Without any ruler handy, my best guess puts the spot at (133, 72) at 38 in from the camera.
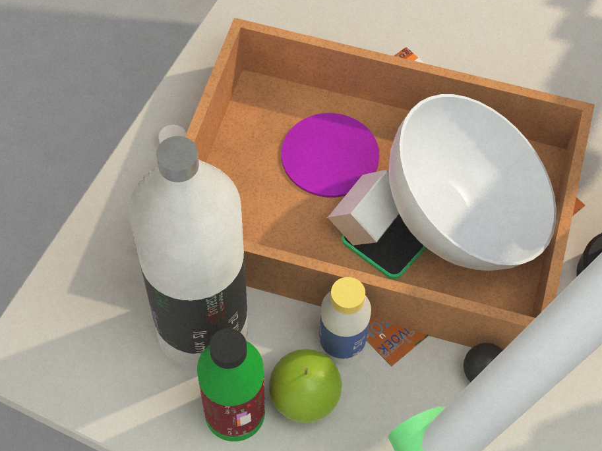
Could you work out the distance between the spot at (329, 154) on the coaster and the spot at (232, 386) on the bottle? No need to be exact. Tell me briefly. roughly 13 in
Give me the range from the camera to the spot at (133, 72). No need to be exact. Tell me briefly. About 85 in from the camera.
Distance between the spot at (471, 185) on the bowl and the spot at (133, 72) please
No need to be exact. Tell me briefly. Looks like 46 in.
